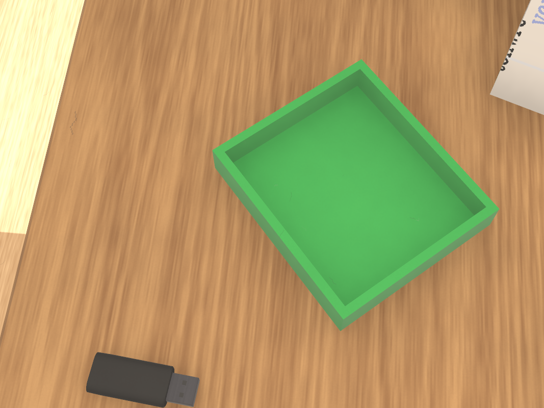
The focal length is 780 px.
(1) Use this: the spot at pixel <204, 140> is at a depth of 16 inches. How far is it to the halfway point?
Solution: 8 inches.
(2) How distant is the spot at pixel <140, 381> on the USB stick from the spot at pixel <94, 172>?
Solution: 4.5 inches.
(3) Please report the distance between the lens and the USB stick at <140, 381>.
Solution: 13.5 inches.
